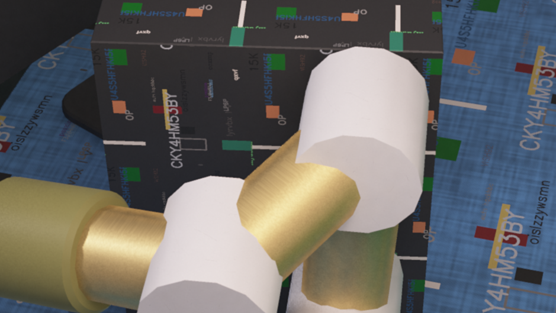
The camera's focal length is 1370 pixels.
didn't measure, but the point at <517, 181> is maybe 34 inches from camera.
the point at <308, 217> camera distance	27.8 inches
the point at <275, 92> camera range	31.7 inches
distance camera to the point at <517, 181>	43.5 inches
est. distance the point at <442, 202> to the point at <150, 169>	12.4 inches
